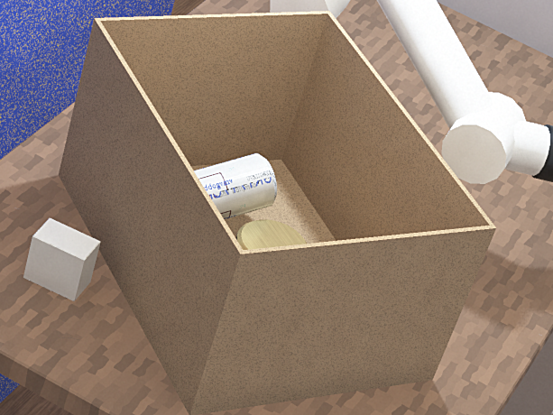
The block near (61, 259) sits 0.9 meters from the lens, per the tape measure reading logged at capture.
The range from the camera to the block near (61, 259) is 0.9 meters.
